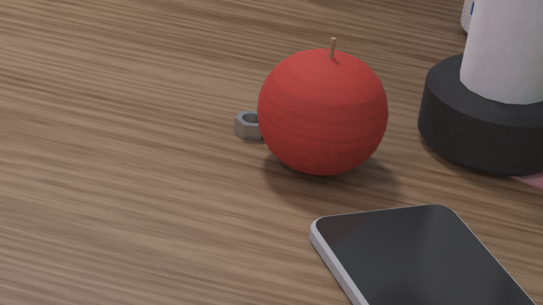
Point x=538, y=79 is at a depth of 595 millimeters.
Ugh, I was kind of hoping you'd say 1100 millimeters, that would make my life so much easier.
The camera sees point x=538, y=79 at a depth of 595 millimeters.
